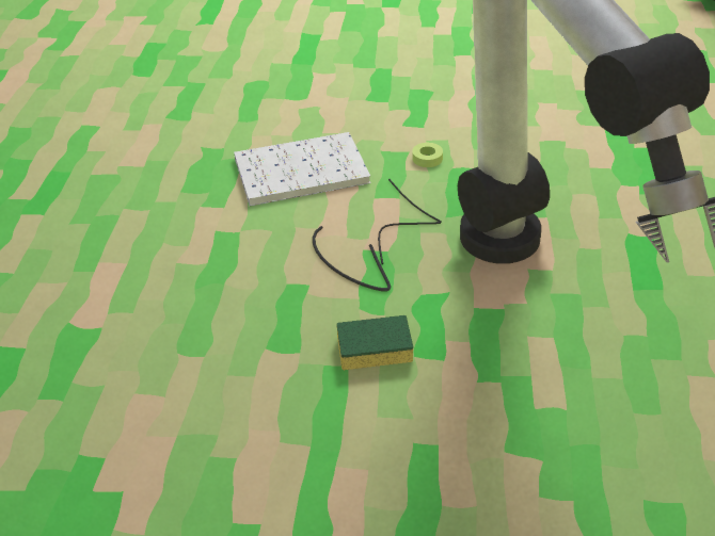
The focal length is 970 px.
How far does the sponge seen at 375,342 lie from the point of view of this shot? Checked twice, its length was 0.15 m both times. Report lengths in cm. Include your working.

Physical size = 15.0 cm (given)
Edge pixels: (338, 346), (411, 338)
Size in the image = √((411 − 338)² + (346 − 338)²) = 73 px
Distance = focal length × physical size / size in the image = 970 × 15.0 / 73 = 199.3 cm
